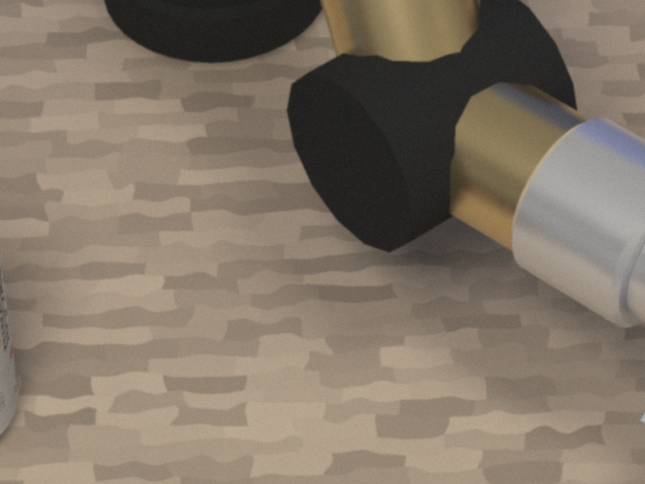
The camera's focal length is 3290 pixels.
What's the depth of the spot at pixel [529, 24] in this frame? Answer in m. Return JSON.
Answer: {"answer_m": 1.38}
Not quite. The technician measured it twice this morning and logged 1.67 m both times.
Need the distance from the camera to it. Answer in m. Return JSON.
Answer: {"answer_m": 1.67}
